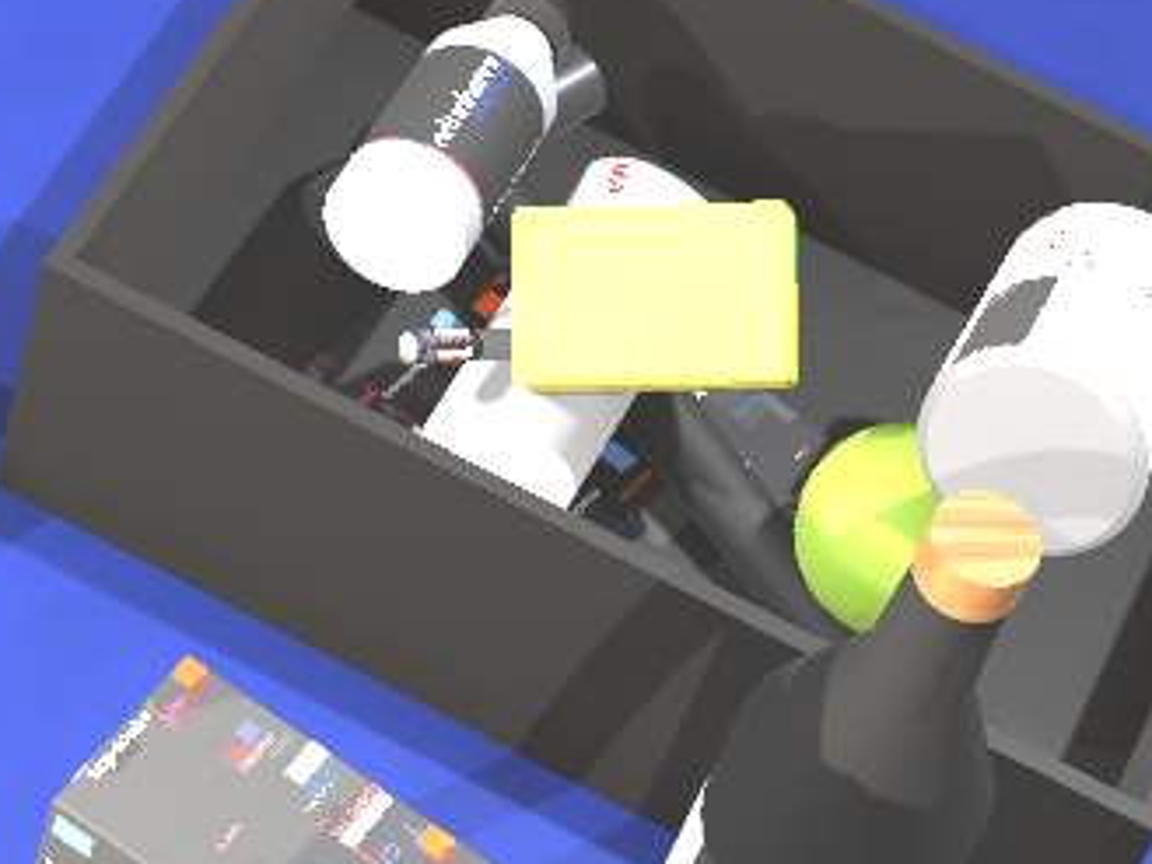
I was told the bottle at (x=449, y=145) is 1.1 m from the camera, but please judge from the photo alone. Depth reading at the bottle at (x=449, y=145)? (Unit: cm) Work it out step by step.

Real size ≈ 4.7 cm
Opposite edges: (395, 98), (518, 179)
Apparent size = √((518 - 395)² + (179 - 98)²) = 147 px
Focal length ≈ 4380 px
Distance from the camera = focal length × real size / apparent size = 4380 × 4.7 / 147 = 140.0 cm
